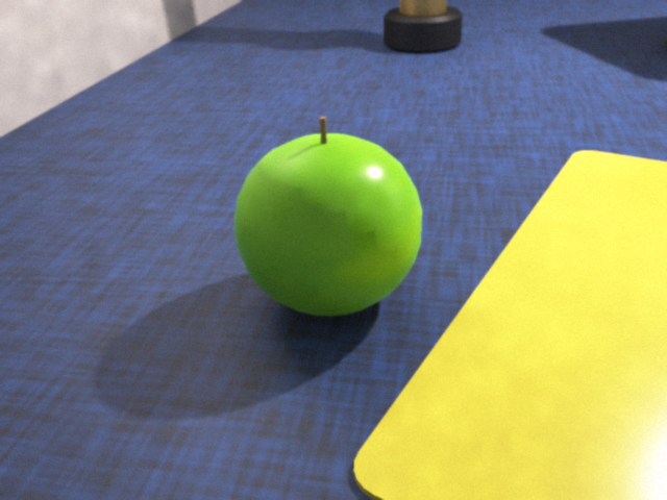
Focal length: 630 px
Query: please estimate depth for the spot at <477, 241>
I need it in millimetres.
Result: About 316 millimetres from the camera.
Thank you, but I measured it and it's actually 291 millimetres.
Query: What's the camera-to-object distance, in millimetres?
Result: No need to estimate: it's 291 millimetres.
